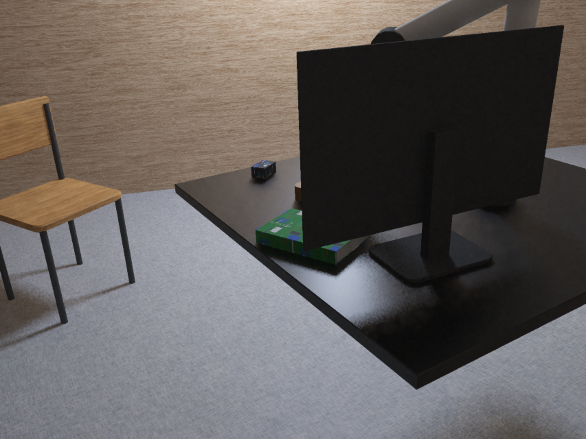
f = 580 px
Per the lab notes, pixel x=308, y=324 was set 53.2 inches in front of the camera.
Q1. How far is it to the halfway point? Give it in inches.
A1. 26.6

